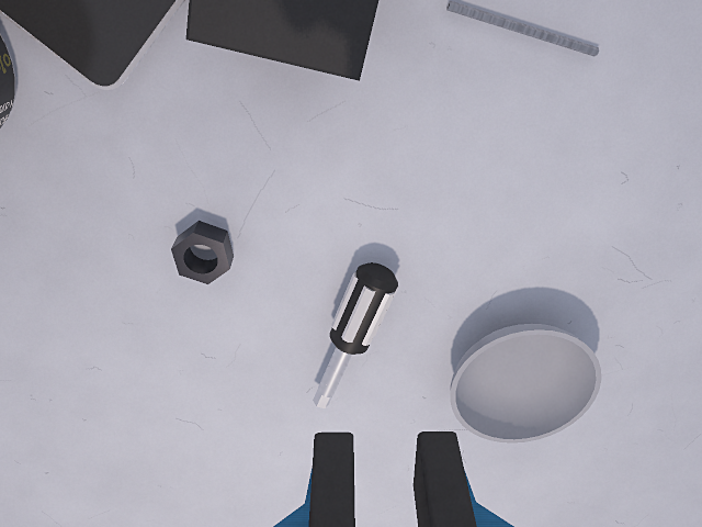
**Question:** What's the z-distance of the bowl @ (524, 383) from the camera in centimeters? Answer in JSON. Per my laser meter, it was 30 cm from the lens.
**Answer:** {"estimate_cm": 30}

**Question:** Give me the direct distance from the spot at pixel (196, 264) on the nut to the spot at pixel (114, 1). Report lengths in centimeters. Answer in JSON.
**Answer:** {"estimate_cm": 10.9}

